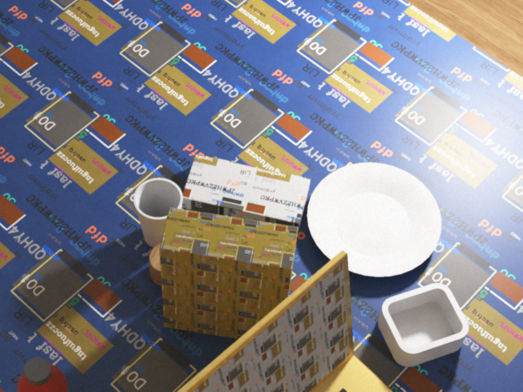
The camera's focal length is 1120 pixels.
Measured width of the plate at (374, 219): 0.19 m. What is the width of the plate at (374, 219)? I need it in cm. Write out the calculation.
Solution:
True size ≈ 19.0 cm (your figure)
Answer: 19.0 cm
